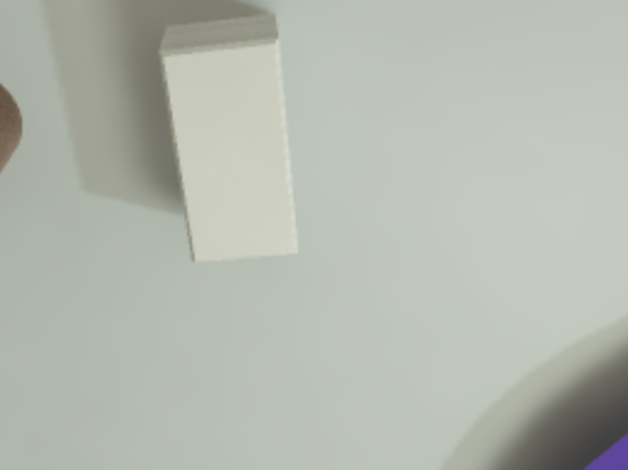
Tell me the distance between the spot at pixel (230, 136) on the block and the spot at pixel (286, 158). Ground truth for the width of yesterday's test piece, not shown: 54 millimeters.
16 millimeters
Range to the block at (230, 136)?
216 millimeters
